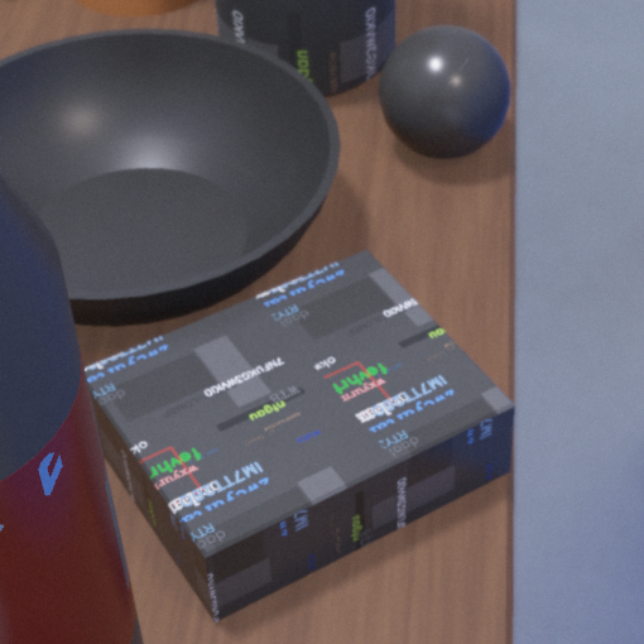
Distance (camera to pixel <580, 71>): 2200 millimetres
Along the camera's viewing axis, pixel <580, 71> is 2200 millimetres out.
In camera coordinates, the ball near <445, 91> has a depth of 476 millimetres.
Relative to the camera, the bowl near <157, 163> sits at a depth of 503 millimetres.
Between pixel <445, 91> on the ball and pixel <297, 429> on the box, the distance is 144 millimetres.
